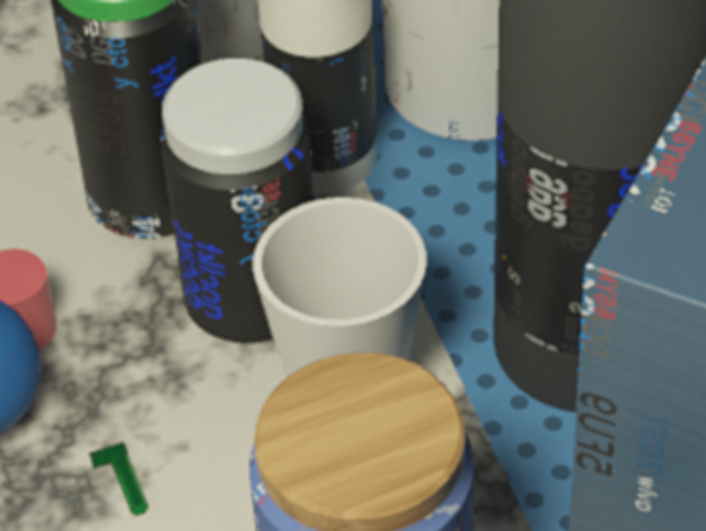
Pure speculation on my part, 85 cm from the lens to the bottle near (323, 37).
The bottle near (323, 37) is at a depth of 100 cm.
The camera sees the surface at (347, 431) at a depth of 81 cm.
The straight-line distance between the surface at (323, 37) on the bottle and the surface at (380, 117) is 12 cm.
